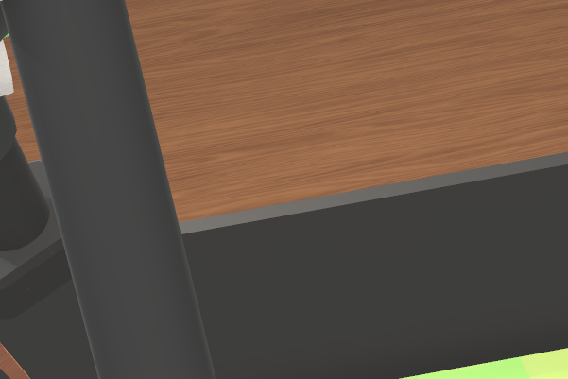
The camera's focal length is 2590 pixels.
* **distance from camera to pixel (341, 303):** 2 m.
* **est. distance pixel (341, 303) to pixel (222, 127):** 2 m.
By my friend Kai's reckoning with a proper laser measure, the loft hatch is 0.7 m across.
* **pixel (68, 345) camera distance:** 2 m.
